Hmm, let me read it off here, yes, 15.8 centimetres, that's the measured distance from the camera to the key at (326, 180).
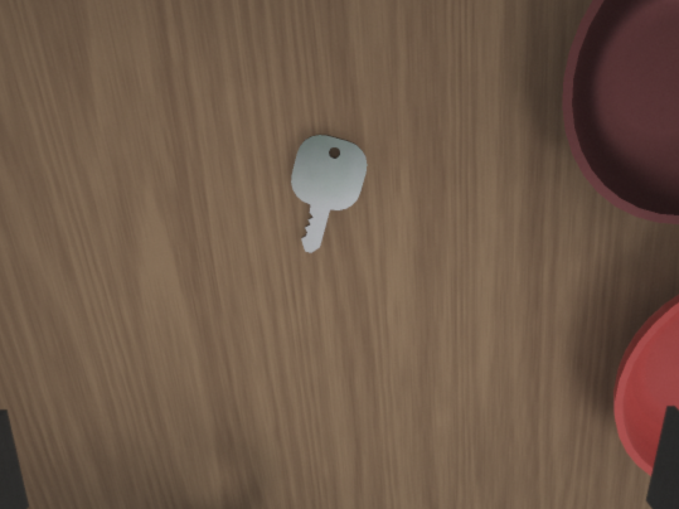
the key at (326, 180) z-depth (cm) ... 15.8
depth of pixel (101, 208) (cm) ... 16.3
